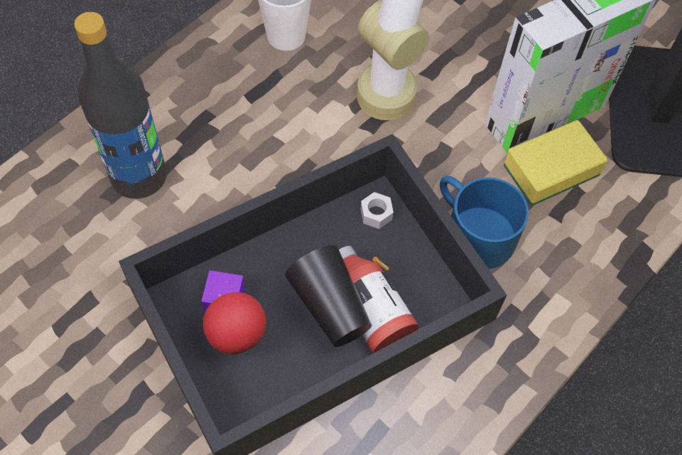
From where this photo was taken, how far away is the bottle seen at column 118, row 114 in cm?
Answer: 102.3 cm
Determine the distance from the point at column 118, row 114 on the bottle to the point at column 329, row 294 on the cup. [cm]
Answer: 31.7 cm
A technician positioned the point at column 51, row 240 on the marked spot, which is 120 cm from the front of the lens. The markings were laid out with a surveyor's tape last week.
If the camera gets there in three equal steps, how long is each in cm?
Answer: 40 cm
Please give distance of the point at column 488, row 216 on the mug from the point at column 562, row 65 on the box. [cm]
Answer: 22.6 cm
